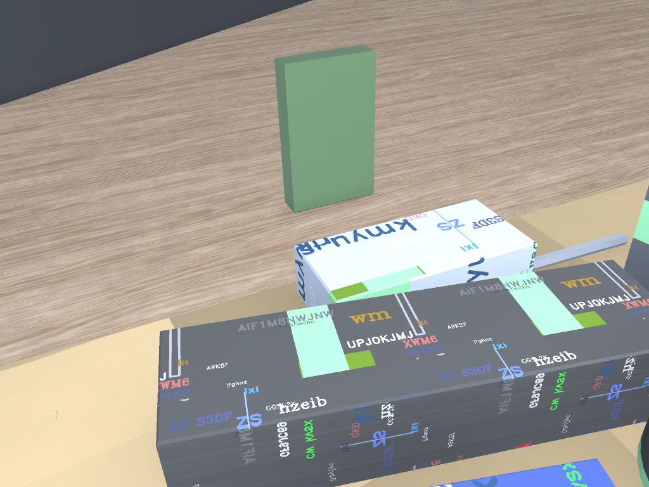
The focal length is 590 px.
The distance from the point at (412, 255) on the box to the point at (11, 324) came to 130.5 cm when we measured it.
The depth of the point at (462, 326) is 19.5 cm.
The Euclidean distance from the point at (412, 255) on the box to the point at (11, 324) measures 130.5 cm.
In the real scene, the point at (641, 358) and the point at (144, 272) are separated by 139.6 cm, point to point.
